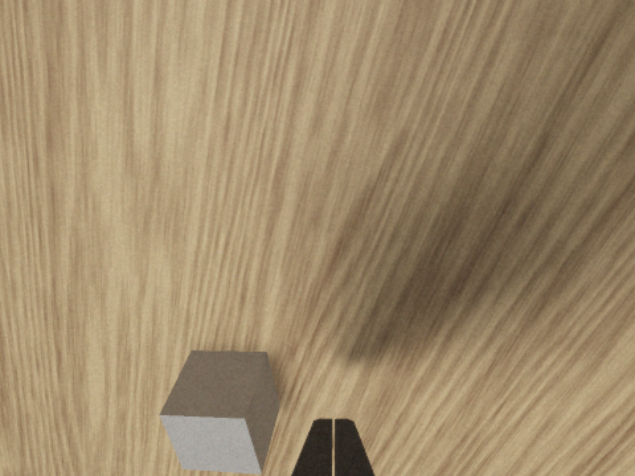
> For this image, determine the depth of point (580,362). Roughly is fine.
16 cm.
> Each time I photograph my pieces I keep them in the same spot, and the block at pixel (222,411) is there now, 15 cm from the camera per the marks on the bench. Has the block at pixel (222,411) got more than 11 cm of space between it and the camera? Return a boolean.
True
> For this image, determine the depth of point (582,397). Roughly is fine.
16 cm.
